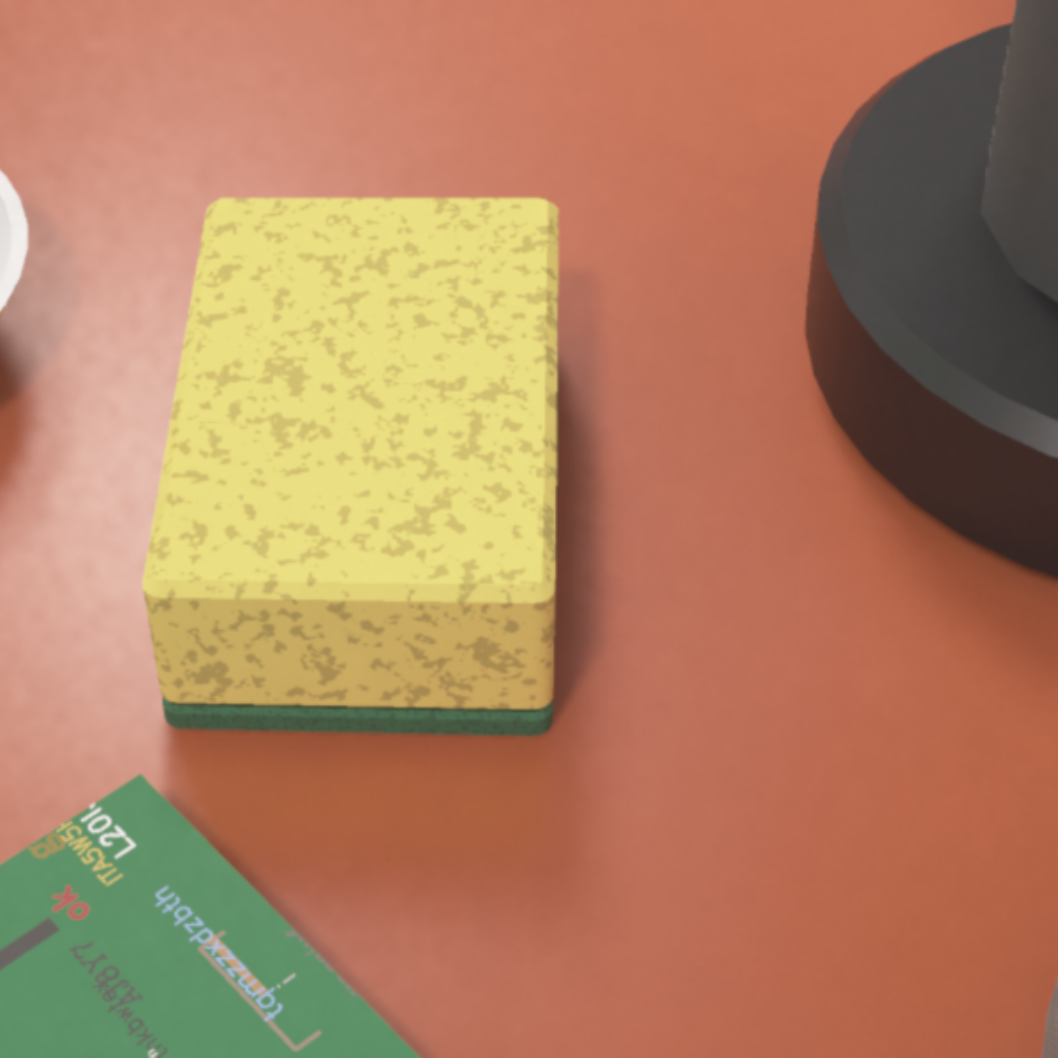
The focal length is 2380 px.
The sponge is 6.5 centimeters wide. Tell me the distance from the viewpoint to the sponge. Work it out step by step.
Actual span = 6.5 cm (your figure)
Edges: (162, 463), (553, 467)
Span in pixels = sqrt((553 - 162)**2 + (467 - 463)**2) = 391 px
Distance from the camera = focal length * actual span / span in pixels = 2380 * 6.5 / 391 = 39.6 cm
